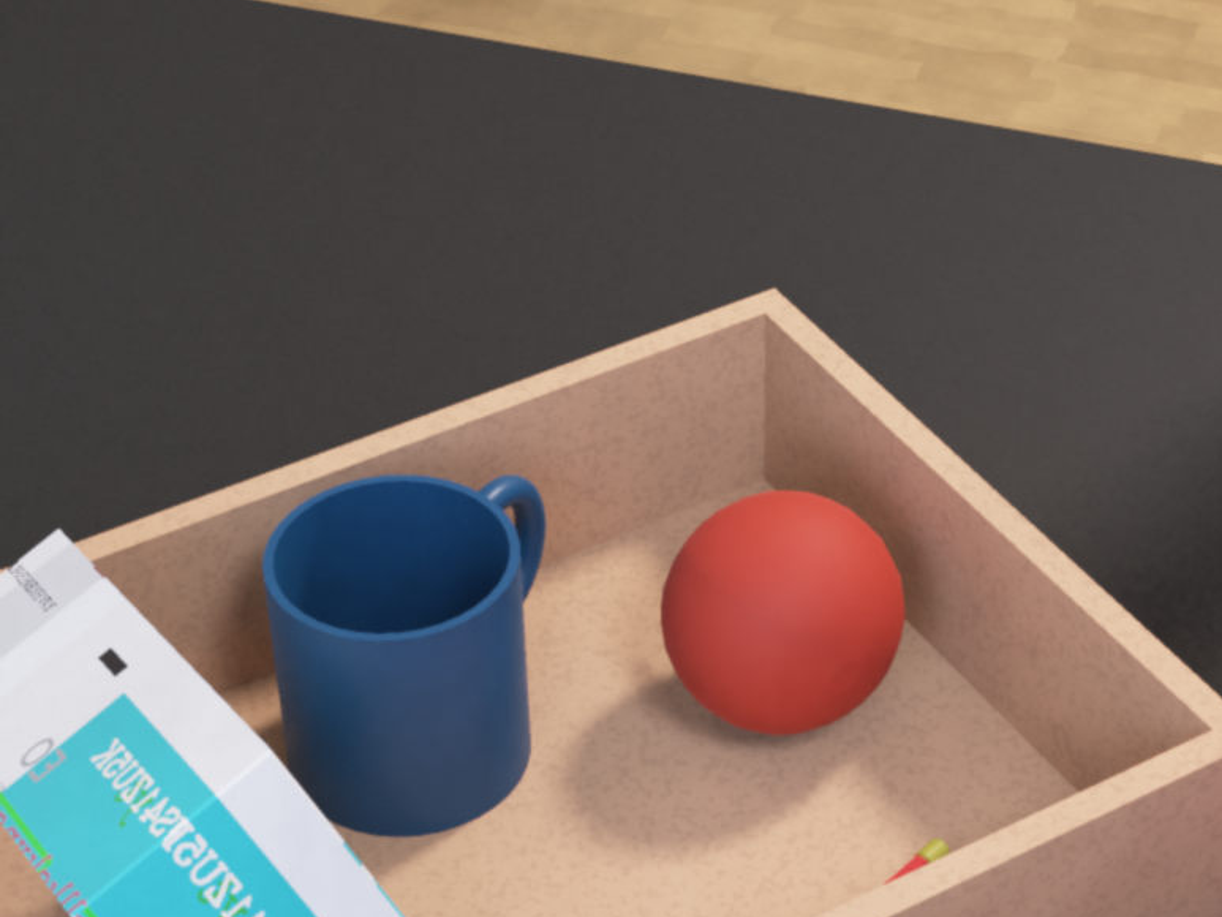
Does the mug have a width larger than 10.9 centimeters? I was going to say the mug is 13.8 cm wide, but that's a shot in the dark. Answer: Nope.
